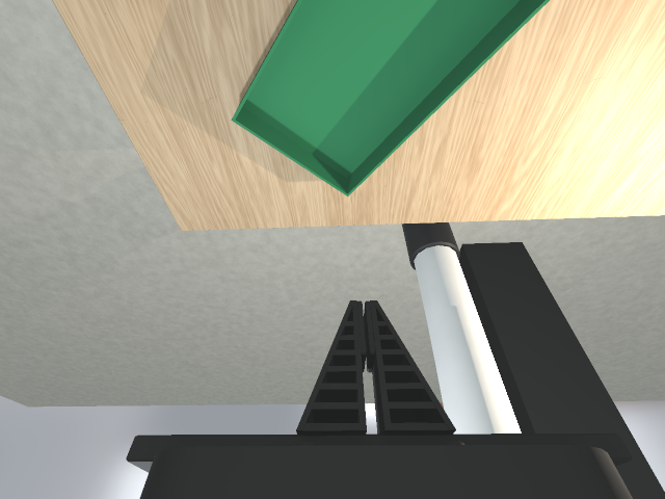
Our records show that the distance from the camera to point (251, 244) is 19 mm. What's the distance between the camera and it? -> I think there's been a mix-up: it looks like 1909 mm, not 19 mm.
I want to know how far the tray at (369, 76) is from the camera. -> 363 mm.
